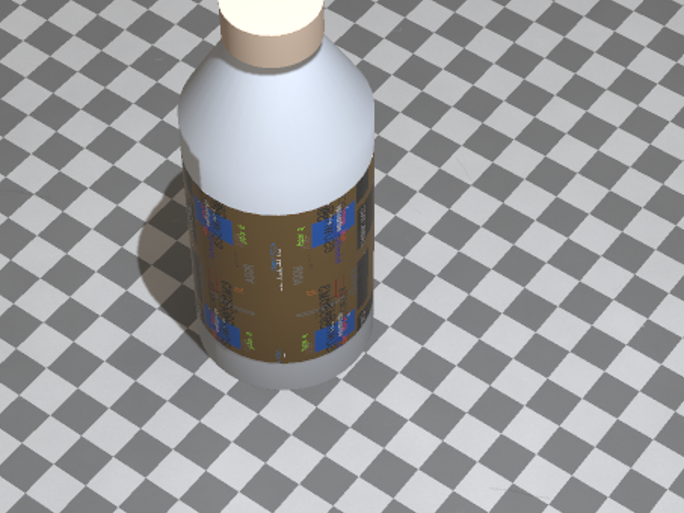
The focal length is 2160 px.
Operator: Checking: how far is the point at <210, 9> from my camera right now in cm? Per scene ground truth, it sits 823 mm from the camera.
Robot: 82.3 cm
